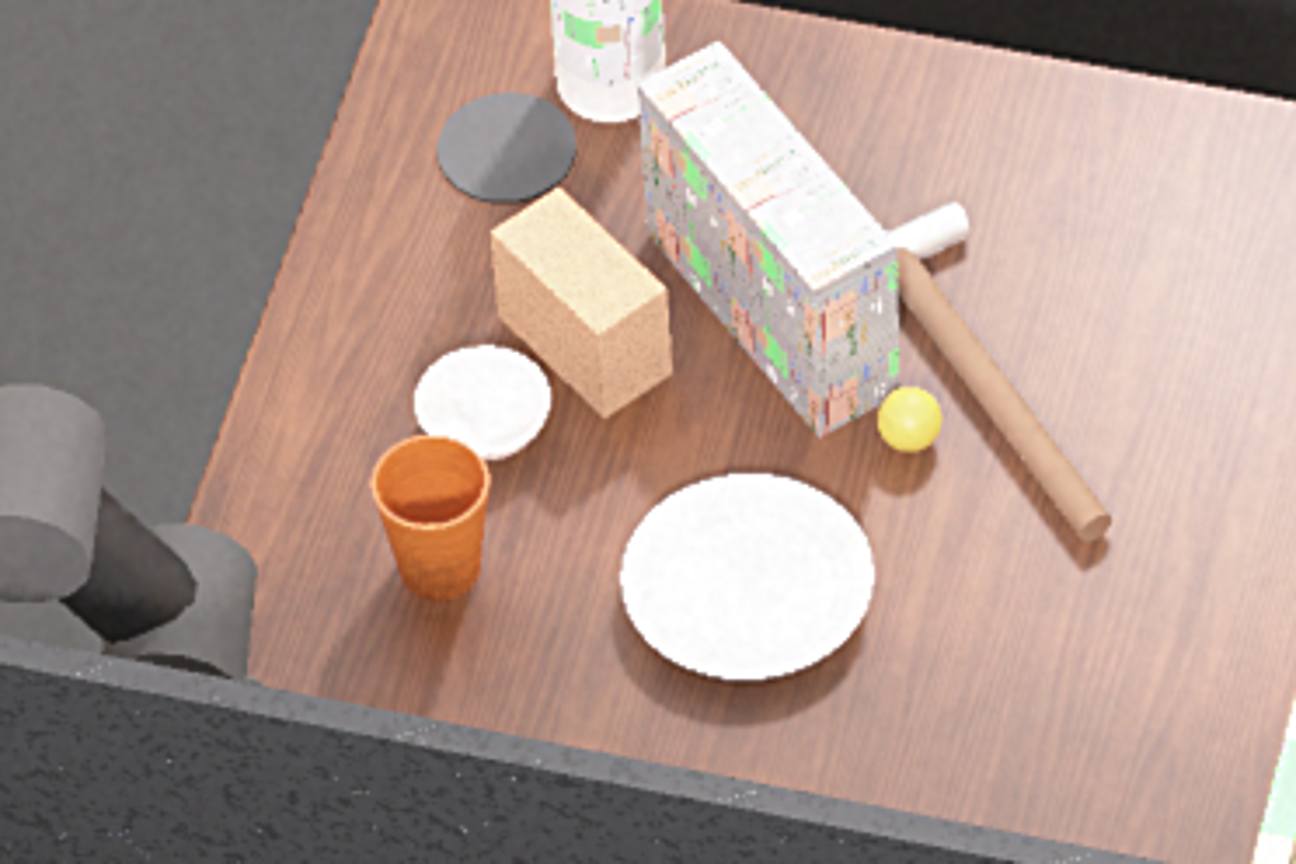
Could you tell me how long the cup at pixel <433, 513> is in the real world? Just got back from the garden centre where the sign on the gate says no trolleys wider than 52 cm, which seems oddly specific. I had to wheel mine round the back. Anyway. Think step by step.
Depth ≈ 494.3 cm
Edge pixels: (430, 437), (430, 597)
Apparent span = 597 − 437 = 160 px
Focal length ≈ 7540 px
Actual span = depth × apparent span ÷ focal length = 494.3 × 160 ÷ 7540 = 10.5 cm
